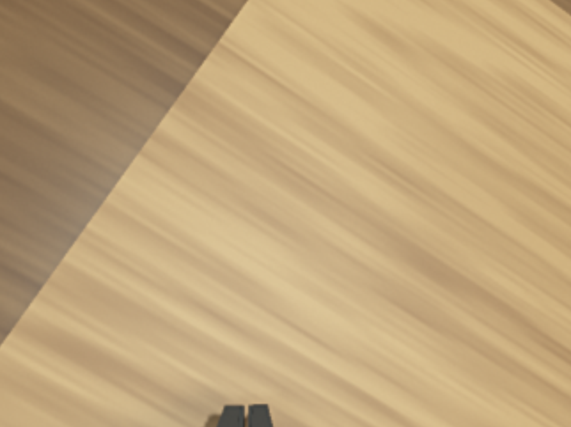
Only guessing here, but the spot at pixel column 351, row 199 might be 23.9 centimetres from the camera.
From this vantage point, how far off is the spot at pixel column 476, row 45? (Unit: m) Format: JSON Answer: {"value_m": 0.218}
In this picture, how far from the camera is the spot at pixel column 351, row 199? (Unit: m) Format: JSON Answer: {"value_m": 0.189}
